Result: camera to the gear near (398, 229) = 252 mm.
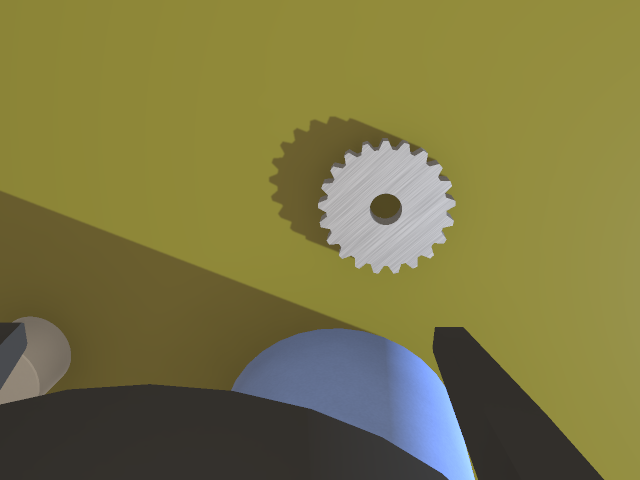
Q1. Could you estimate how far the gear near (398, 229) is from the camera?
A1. 252 mm.

